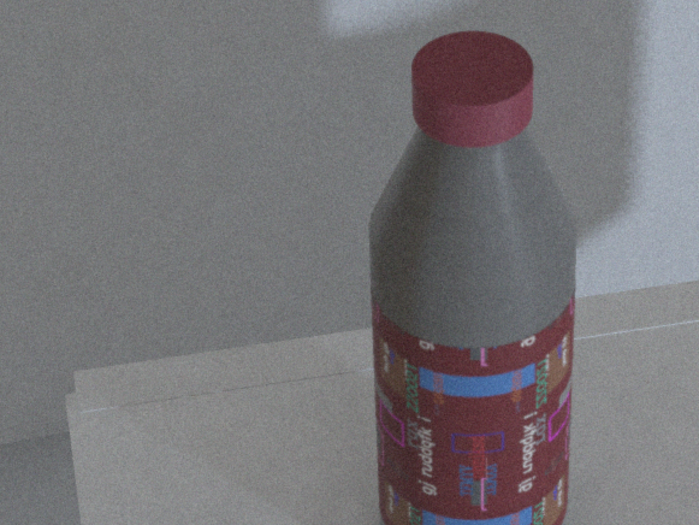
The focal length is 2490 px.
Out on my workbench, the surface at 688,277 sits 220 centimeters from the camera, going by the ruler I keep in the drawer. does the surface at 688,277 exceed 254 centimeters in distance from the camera No
